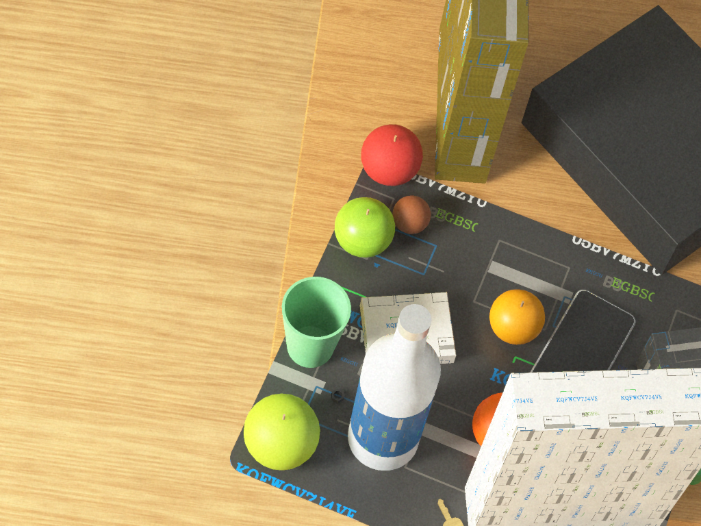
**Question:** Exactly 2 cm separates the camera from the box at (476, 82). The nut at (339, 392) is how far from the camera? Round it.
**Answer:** 2 m or so.

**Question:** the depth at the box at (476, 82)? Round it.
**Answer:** 2 cm can't be right. It looks like about 2 m.

